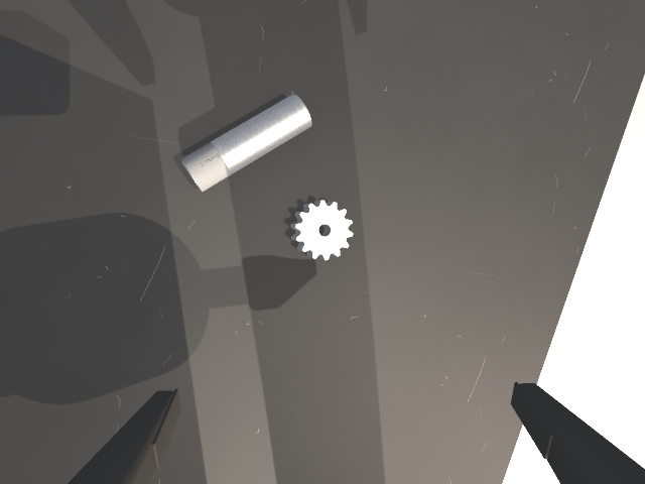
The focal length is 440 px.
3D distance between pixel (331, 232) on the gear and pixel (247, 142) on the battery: 61 mm
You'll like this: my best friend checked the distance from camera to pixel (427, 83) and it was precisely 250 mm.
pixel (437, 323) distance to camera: 260 mm
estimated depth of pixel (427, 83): 250 mm
